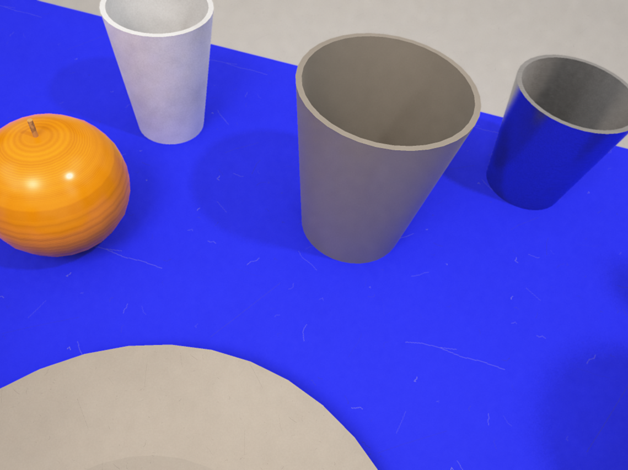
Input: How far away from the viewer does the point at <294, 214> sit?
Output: 34.6 cm
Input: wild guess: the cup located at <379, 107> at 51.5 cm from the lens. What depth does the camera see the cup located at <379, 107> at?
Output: 31.9 cm
